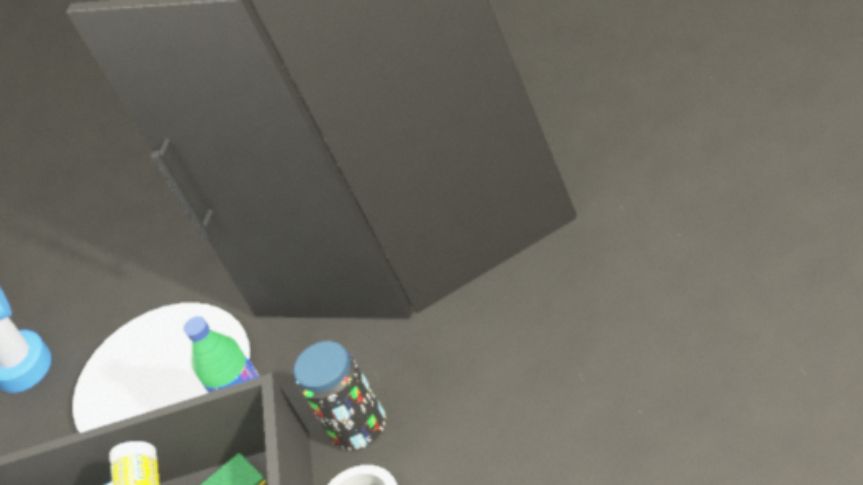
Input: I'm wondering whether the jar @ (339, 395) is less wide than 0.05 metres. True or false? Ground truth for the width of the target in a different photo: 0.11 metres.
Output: false
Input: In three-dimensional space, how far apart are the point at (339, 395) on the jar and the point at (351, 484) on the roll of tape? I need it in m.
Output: 0.11 metres
